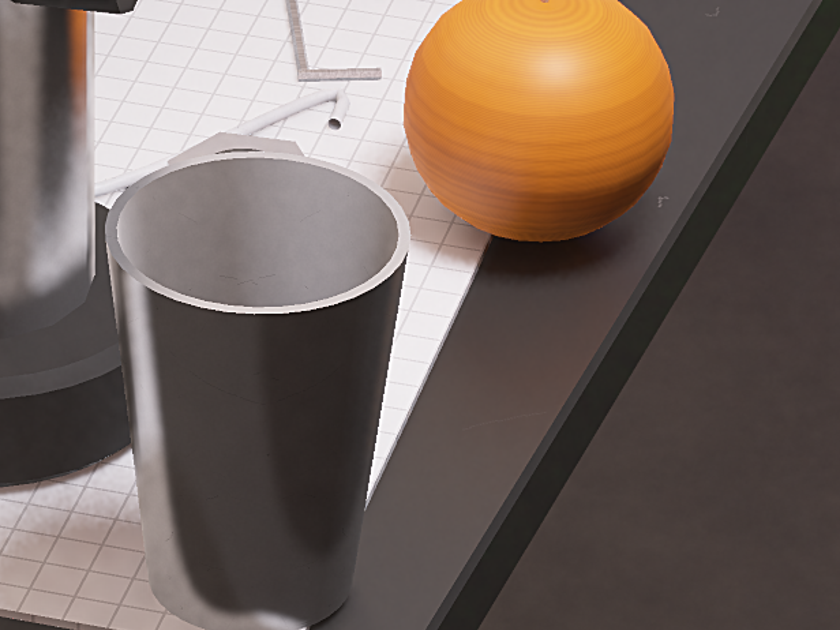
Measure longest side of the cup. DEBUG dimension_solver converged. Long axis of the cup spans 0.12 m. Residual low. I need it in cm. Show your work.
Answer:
True span ≈ 12.0 cm (as stated)
Answer: 12.0 cm
